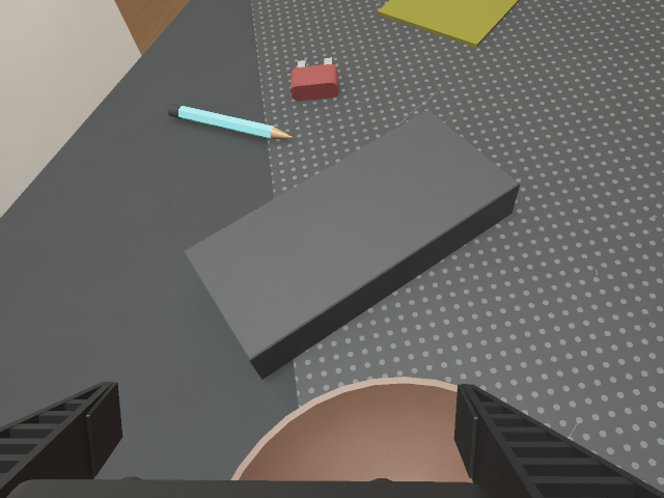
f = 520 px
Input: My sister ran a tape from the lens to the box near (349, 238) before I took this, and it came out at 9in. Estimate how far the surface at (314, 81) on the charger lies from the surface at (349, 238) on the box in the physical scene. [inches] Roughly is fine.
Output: approx. 5in
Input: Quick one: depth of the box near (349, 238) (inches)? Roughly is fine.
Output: 9in
